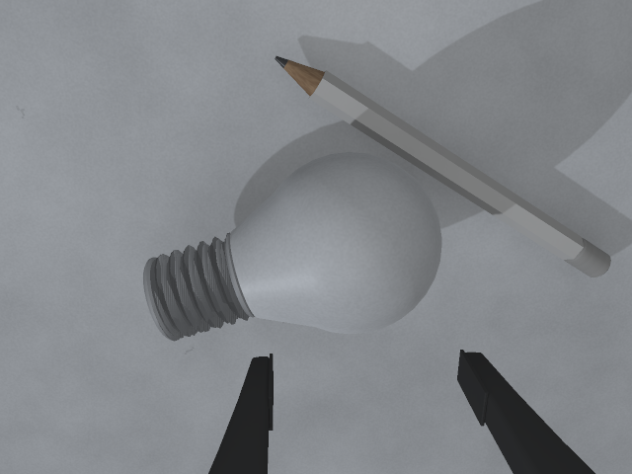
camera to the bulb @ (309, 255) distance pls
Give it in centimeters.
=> 13 cm
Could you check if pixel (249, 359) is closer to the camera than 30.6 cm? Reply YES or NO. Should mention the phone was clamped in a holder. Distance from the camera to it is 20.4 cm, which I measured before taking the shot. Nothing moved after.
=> YES
